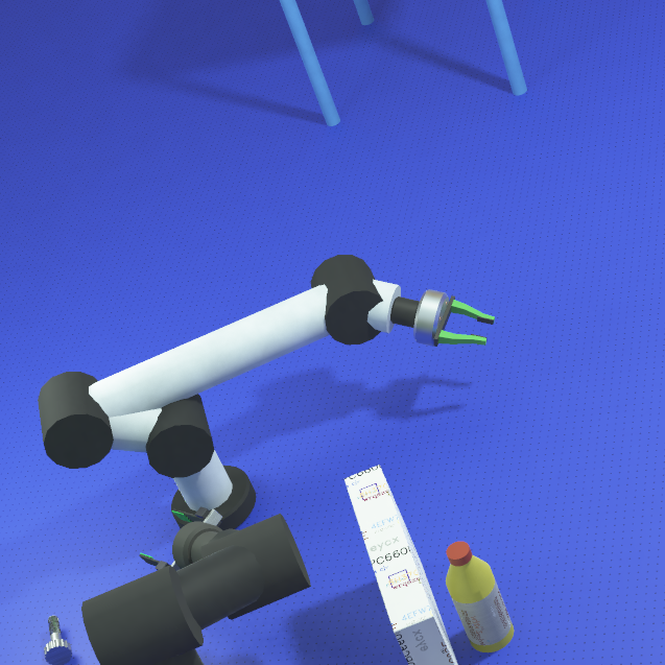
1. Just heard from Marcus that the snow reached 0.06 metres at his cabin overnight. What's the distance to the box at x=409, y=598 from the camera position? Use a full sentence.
The z-distance from the camera to the box at x=409, y=598 is 1.93 metres.
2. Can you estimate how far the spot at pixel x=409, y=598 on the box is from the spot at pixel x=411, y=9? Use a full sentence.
The direct distance between the spot at pixel x=409, y=598 on the box and the spot at pixel x=411, y=9 works out to 1.86 metres.
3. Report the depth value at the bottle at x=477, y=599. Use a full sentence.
The range from the camera to the bottle at x=477, y=599 is 2.02 metres.
